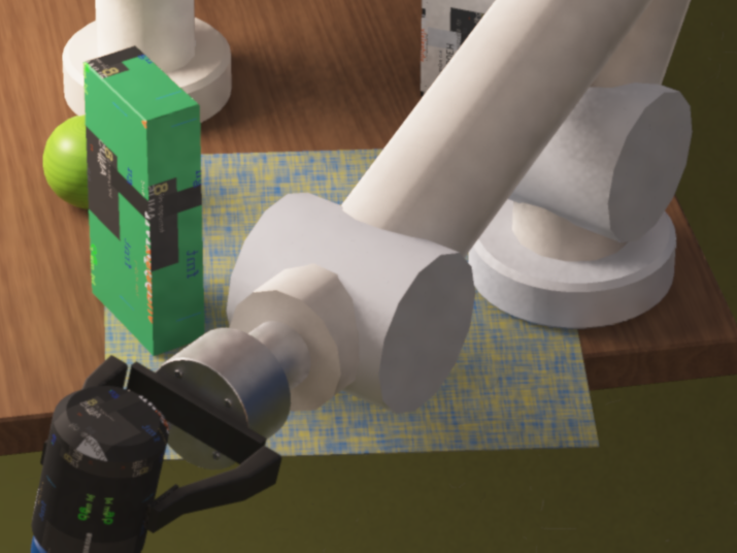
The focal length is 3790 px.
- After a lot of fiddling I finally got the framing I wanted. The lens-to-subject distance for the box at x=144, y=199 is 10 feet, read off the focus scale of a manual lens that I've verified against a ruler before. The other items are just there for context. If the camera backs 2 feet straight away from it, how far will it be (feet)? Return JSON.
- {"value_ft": 12}
